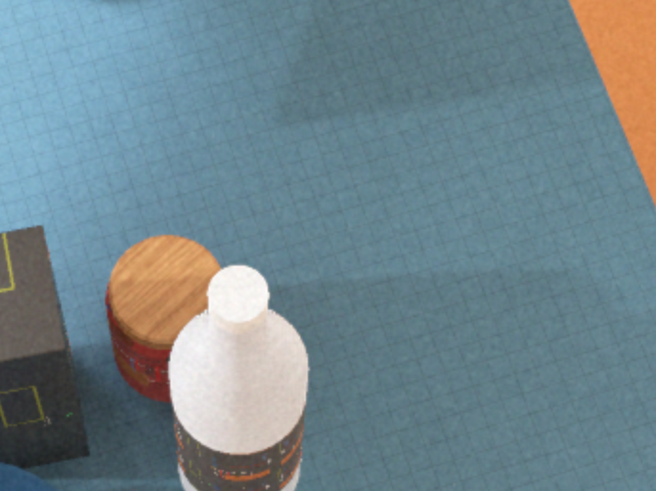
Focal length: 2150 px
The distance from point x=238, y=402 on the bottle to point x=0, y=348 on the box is 13.2 cm.
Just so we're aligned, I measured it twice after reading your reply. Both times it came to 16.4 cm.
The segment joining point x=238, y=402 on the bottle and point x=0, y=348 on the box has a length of 16.4 cm.
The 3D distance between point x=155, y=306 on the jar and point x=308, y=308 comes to 18.6 cm.
